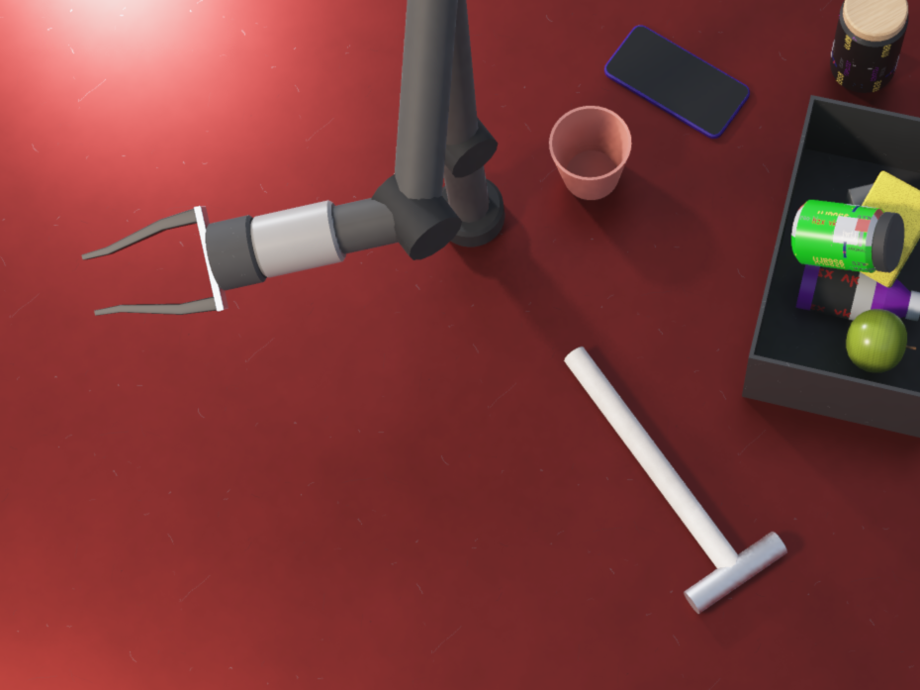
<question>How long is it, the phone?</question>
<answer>Roughly 0.15 m at its longest.</answer>
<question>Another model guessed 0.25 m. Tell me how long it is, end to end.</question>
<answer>0.15 m or so.</answer>
